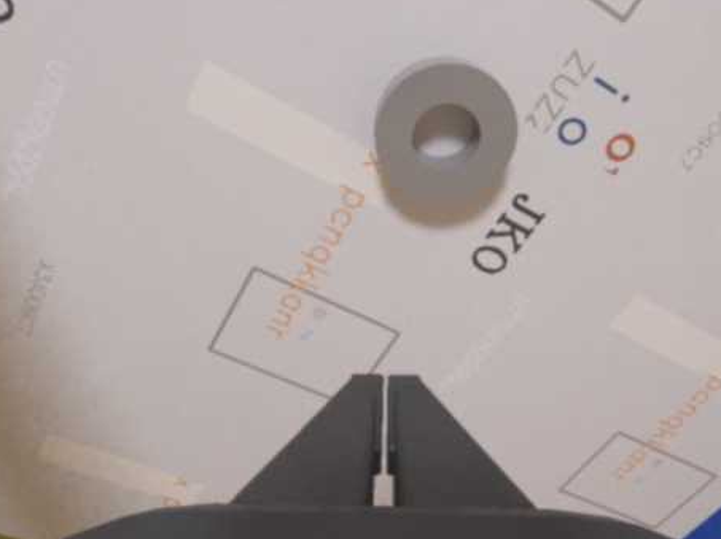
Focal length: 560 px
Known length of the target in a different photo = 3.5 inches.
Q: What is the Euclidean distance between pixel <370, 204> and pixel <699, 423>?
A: 10.9 inches
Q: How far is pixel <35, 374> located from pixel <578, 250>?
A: 13 inches
